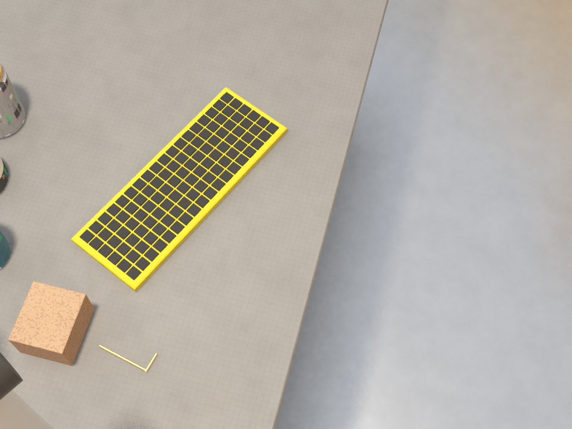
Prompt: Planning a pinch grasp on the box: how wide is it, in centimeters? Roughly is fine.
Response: 9 centimeters.

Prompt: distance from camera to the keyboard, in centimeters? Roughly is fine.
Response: 121 centimeters.

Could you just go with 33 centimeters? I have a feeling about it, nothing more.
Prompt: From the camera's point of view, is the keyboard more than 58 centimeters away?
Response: Yes.

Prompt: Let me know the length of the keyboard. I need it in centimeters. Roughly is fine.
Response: 36 centimeters.

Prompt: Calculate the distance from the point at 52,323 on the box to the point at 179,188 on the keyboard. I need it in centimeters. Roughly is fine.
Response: 28 centimeters.

